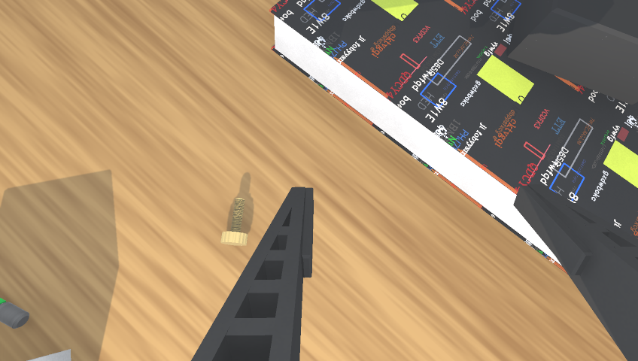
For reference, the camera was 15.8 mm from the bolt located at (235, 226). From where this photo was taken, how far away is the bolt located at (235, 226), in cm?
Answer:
Roughly 15.8 cm. The 15.8 mm figure must have the wrong number or unit.
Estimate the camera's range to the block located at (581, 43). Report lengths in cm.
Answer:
15.6 cm
